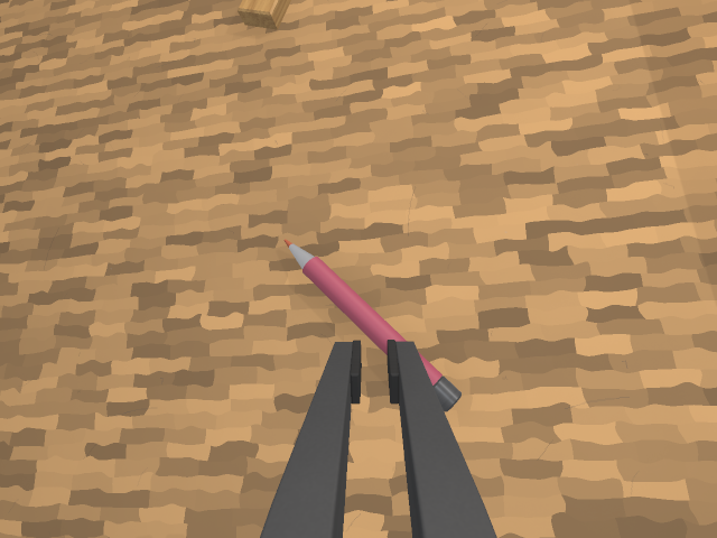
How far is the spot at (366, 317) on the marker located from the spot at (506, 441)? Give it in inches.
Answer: 4in
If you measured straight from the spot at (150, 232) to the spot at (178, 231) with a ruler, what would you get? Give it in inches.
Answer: 0.9in
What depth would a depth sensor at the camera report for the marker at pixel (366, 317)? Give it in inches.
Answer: 8.7in
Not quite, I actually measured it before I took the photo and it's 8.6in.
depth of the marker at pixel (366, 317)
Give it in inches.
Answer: 8.6in
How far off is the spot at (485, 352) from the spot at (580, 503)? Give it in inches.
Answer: 3.3in
